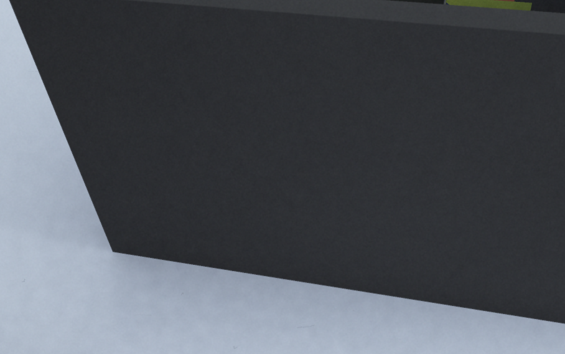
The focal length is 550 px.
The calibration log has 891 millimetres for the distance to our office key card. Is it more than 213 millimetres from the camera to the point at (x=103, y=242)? Yes
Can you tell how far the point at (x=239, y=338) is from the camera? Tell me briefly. Maybe 214 millimetres.
